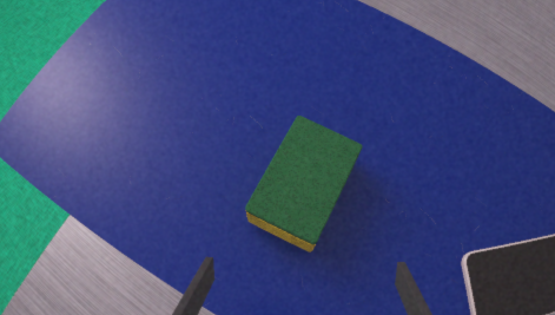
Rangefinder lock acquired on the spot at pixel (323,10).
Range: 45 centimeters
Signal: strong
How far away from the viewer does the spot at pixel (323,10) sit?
45 centimeters
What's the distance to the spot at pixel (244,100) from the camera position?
39.8 centimeters
